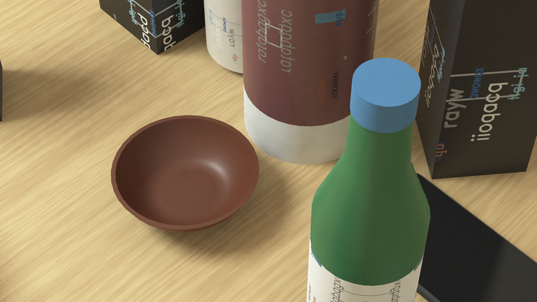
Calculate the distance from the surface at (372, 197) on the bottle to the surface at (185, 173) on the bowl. 250 millimeters
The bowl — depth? 719 millimeters
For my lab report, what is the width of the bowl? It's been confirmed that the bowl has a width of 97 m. I think there's been a mix-up: it looks like 97 millimeters, not 97 m.
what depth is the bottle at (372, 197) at 493 millimeters
